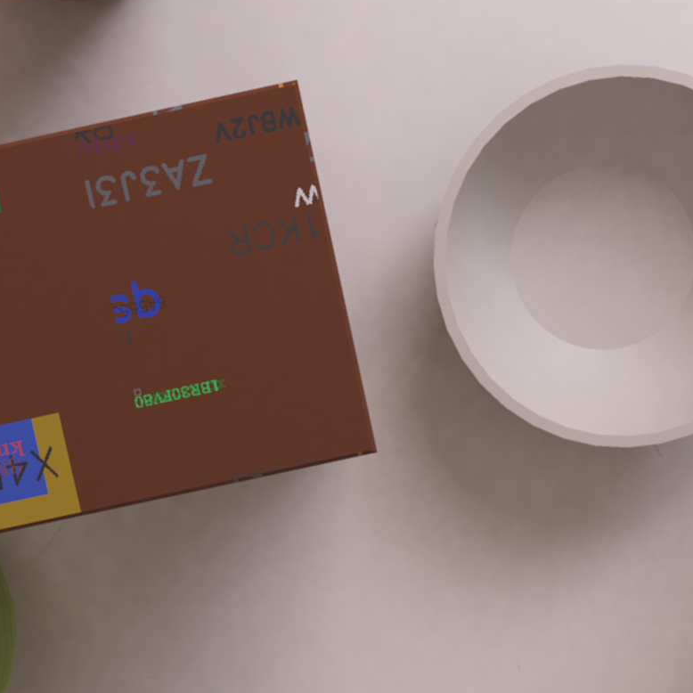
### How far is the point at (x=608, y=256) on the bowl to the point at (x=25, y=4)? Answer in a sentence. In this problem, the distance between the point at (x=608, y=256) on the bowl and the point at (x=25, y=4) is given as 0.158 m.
I get 0.158 m.

